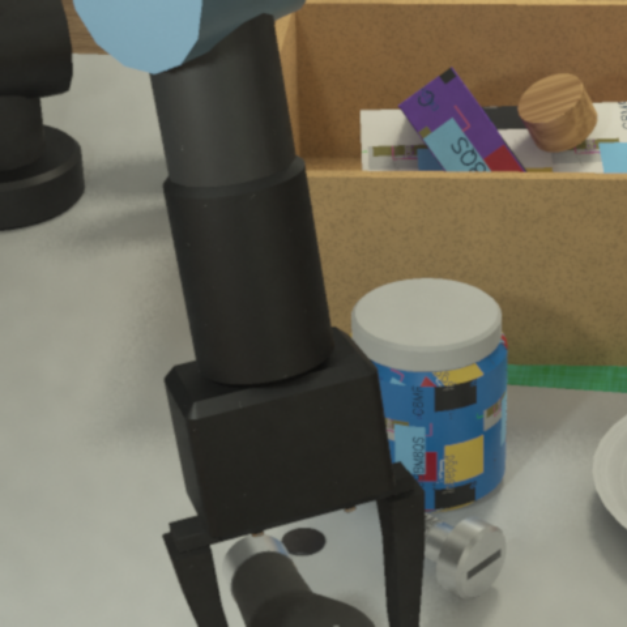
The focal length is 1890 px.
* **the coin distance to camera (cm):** 95.5
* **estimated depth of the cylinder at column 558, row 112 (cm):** 117.1
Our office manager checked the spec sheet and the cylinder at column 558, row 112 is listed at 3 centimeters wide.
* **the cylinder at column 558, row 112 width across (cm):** 3
